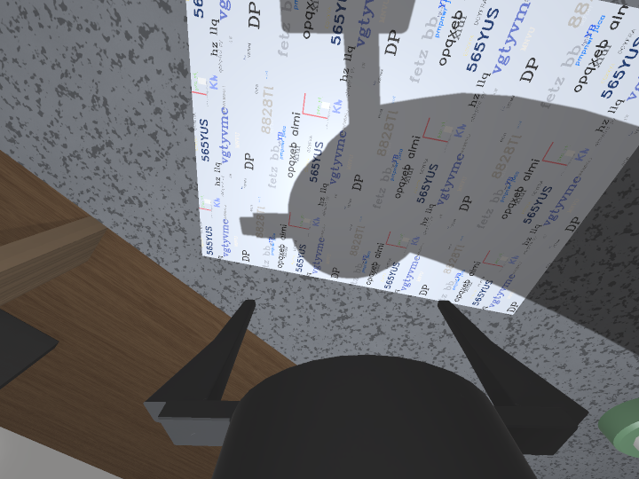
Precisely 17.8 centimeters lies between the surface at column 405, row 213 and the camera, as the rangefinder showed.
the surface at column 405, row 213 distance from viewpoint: 17.8 centimeters.
